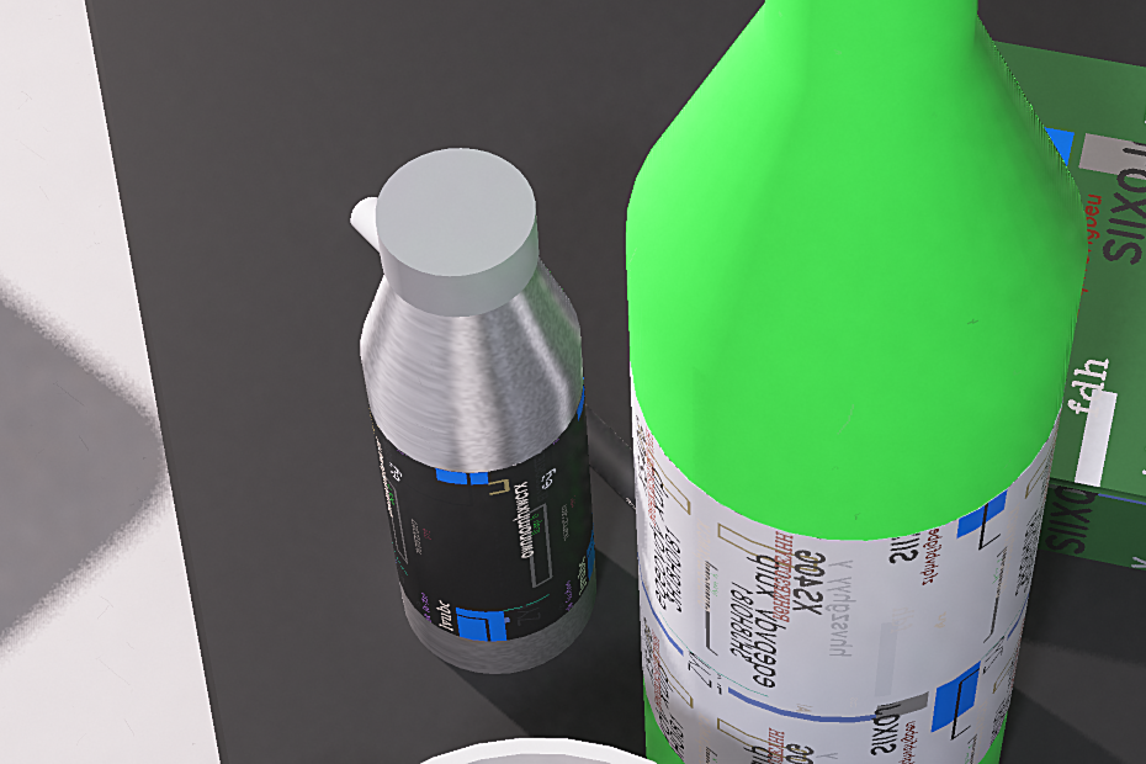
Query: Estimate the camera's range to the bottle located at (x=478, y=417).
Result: Along the camera's viewing axis, the bottle located at (x=478, y=417) is 22.3 inches out.
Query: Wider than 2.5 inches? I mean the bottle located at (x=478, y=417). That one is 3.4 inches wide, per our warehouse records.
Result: yes
